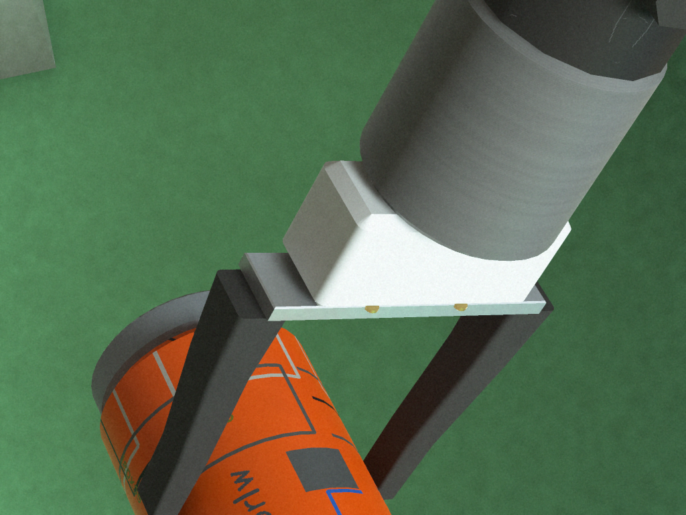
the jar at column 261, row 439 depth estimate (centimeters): 65.3
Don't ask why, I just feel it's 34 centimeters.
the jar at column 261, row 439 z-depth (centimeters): 65.3
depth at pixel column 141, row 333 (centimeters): 68.9
